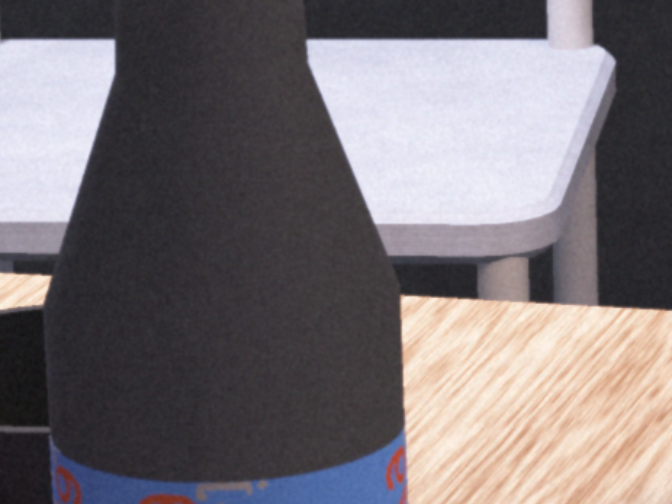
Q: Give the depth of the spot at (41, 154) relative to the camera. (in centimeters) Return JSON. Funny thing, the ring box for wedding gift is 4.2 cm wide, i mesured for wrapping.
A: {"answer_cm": 251.8}
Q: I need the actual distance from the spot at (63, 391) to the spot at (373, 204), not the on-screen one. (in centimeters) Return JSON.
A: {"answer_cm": 166.6}
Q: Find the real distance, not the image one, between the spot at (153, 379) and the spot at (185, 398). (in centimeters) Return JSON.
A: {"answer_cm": 0.6}
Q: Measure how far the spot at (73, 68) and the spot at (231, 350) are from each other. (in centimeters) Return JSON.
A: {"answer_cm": 202.9}
